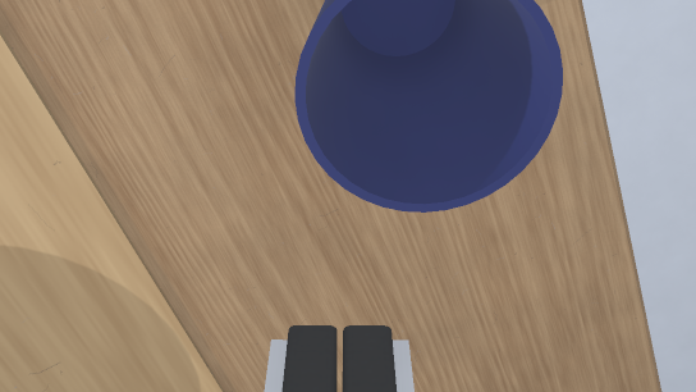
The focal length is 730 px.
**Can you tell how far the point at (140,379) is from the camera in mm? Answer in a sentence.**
That's 396 millimeters.

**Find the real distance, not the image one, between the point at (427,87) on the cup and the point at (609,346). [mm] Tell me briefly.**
Around 203 millimeters.

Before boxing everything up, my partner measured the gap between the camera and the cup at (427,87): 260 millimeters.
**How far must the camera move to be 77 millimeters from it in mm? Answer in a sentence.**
That comes to 183 millimeters.

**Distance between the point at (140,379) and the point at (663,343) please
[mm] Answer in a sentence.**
I get 1016 millimeters.

